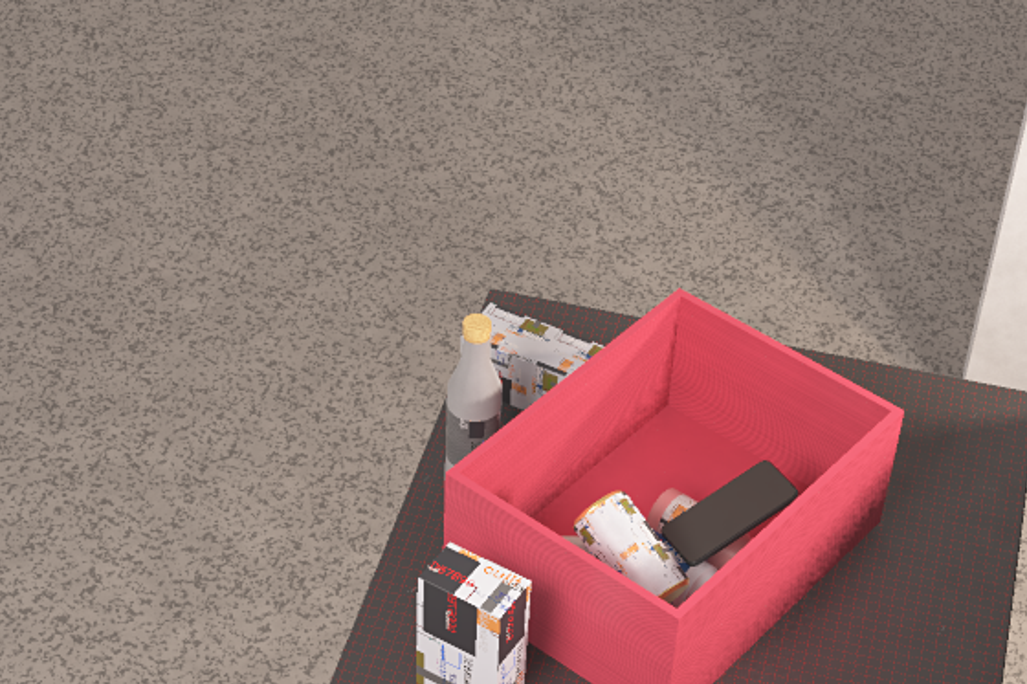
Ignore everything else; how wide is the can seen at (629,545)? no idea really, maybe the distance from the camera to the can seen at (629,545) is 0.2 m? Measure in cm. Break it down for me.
Distance from the camera ≈ 235.1 cm
Opposite edges: (611, 568), (655, 535)
Apparent size = √((655 − 611)² + (568 − 535)²) = 55 px
Focal length ≈ 2290 px
Physical size = distance from the camera × apparent size / focal length = 235.1 × 55 / 2290 = 5.6 cm
